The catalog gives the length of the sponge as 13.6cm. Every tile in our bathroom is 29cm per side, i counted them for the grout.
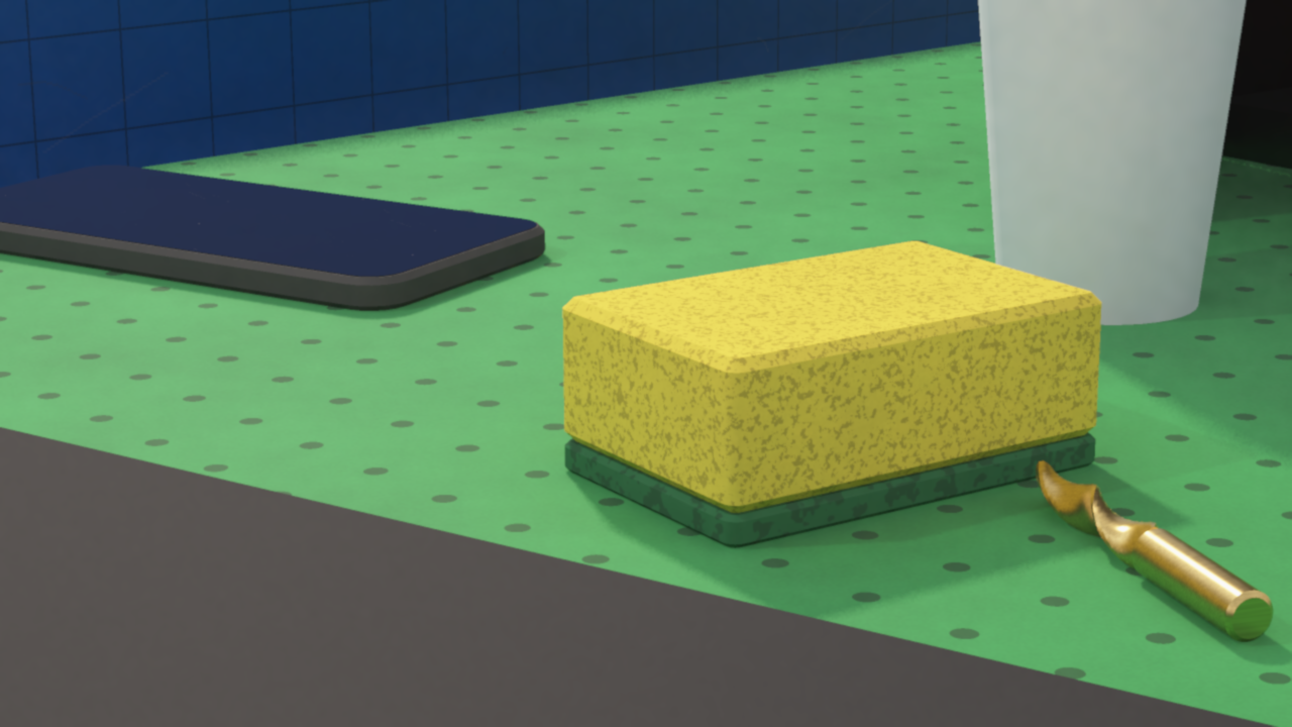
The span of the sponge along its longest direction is 13.6cm.
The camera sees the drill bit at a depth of 58.5cm.
